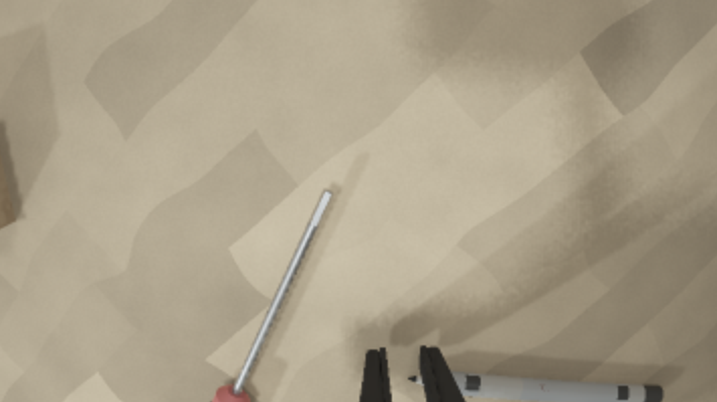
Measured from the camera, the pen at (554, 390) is 0.147 metres away.
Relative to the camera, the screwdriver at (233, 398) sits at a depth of 0.146 metres.
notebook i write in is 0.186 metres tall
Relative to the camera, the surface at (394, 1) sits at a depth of 0.125 metres.
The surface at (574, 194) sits 0.137 metres from the camera.
